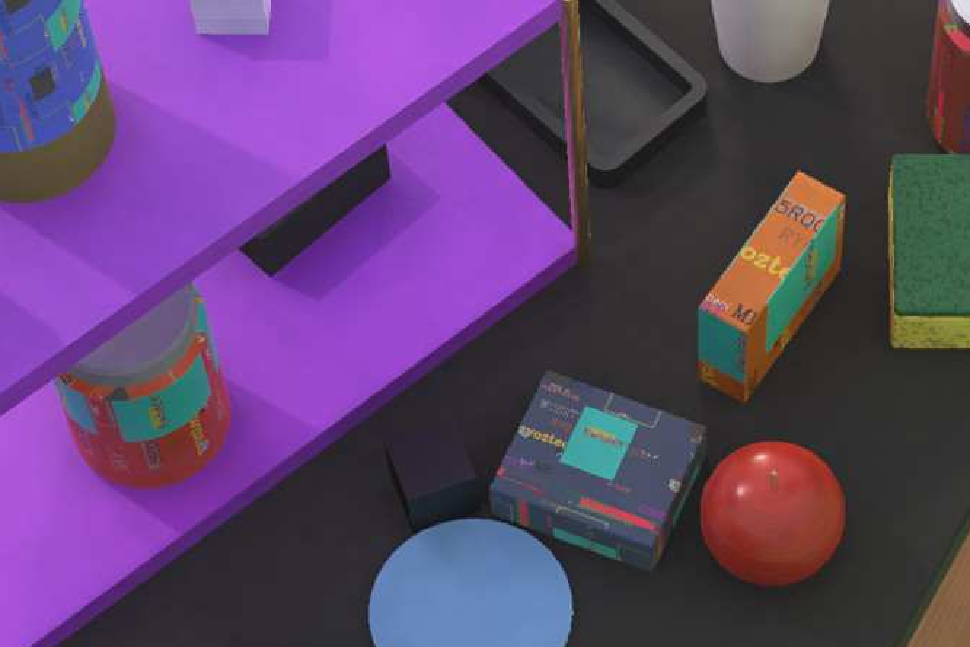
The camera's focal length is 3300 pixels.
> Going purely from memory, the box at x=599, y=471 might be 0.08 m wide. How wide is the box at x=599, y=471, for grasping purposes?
0.09 m
